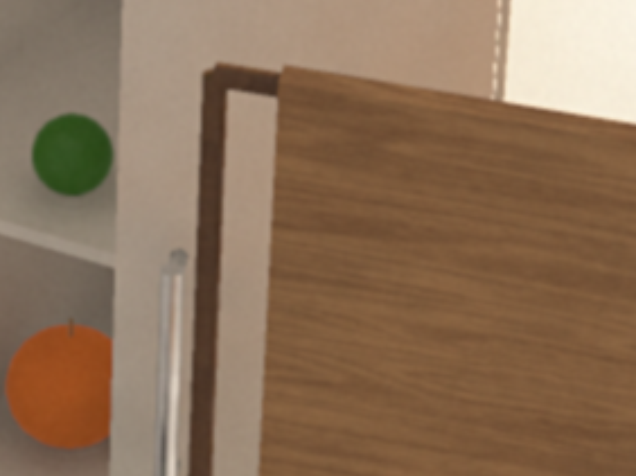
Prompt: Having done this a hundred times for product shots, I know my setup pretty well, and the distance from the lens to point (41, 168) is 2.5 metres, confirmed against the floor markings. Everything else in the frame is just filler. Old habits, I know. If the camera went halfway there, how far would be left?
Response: 1.25 metres.

